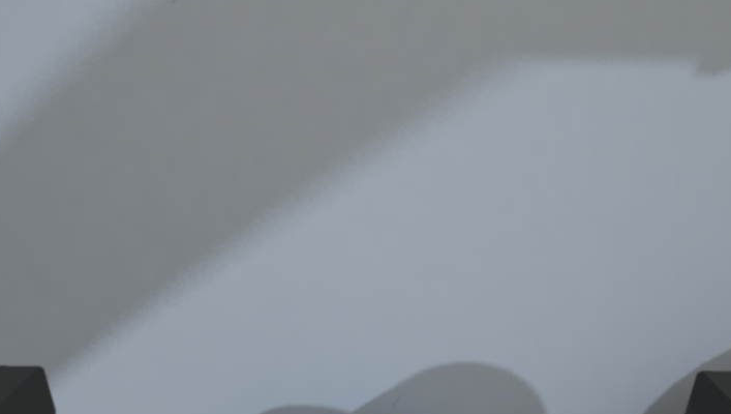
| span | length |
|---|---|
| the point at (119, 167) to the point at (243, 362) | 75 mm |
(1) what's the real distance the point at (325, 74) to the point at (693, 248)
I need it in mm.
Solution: 125
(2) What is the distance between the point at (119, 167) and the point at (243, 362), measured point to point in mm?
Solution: 75
